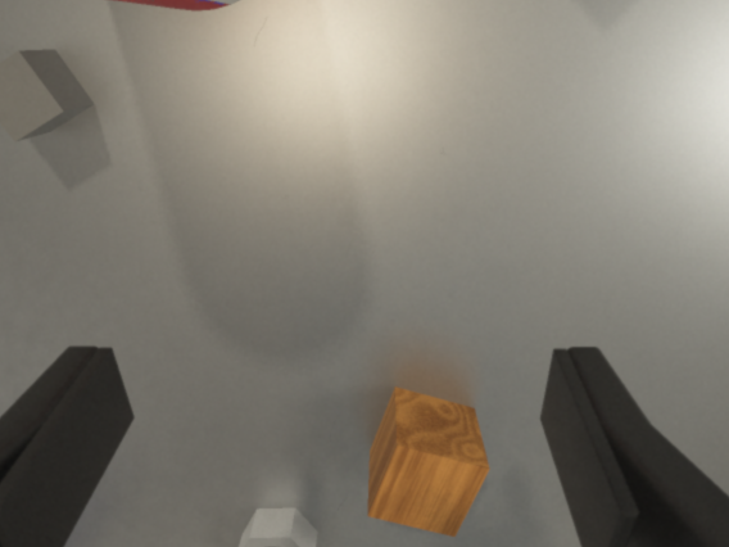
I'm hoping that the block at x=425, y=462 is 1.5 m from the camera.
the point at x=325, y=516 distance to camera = 0.266 m
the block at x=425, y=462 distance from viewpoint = 0.204 m
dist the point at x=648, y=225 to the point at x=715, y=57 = 0.06 m
